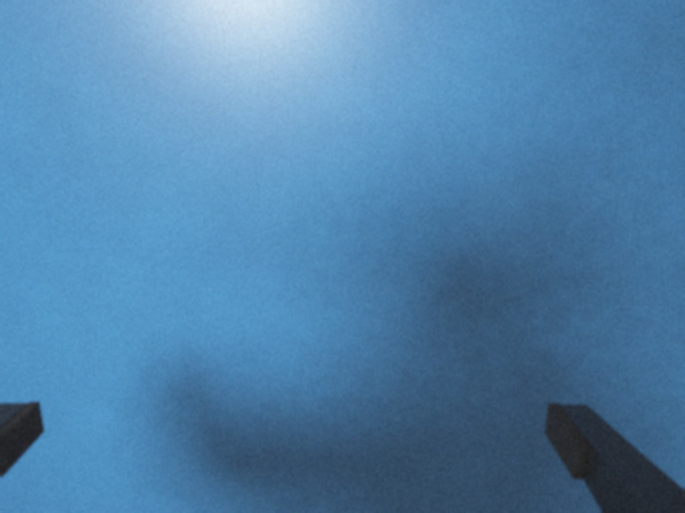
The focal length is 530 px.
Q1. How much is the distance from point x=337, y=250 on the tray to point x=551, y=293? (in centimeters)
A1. 7.7

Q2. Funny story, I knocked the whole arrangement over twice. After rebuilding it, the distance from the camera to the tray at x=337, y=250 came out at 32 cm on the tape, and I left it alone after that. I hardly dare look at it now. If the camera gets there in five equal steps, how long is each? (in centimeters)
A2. 6.4

